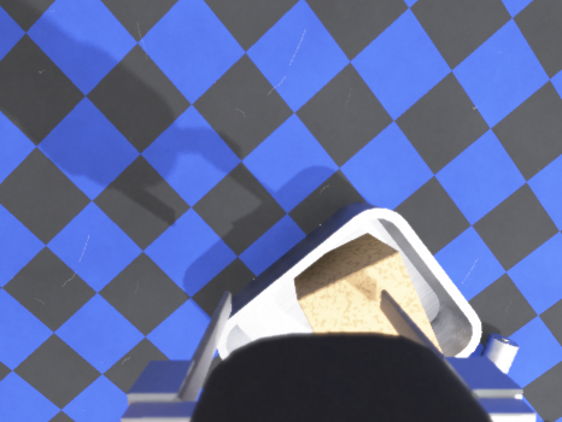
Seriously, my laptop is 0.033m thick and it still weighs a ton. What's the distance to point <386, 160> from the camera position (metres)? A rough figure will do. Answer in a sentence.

Point <386, 160> is at a depth of 0.2m.

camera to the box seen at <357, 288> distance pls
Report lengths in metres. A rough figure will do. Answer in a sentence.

The depth at the box seen at <357, 288> is 0.15m.

